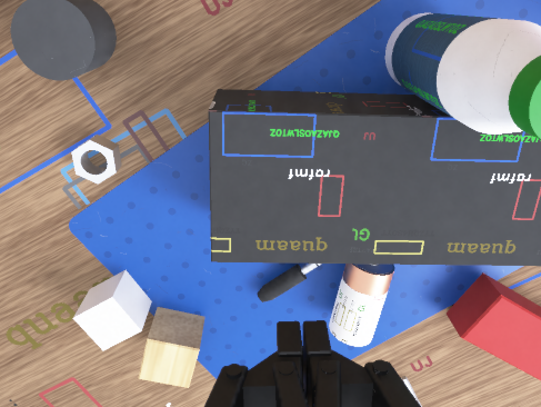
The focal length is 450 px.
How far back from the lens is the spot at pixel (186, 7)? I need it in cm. It's 26.2 cm away.
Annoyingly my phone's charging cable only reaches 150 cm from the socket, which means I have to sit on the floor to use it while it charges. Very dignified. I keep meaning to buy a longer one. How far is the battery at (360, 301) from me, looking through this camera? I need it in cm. 31.3 cm.
